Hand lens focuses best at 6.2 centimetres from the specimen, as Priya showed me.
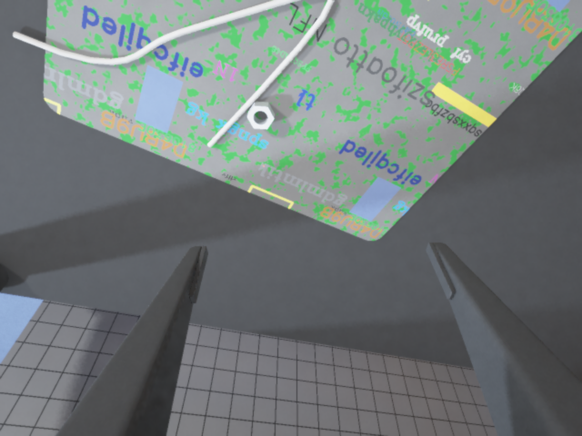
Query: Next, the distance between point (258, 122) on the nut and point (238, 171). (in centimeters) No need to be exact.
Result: It comes to 6 centimetres.
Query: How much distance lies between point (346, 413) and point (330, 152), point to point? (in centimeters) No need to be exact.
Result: My estimate is 54 centimetres.
